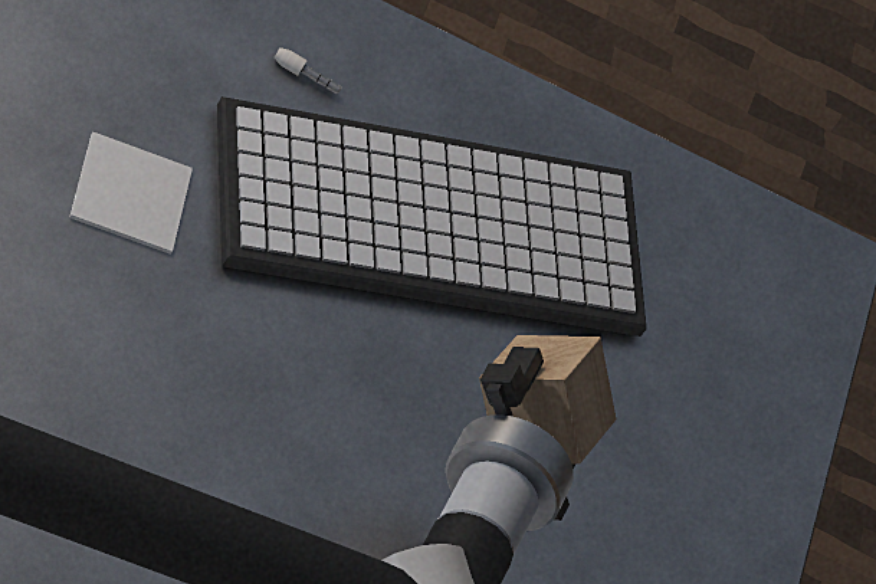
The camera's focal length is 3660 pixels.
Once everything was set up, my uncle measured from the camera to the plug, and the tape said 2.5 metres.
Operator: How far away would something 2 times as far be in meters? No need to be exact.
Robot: Going by the figure you gave, it's 5 metres.
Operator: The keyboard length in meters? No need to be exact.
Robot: 0.3 metres.
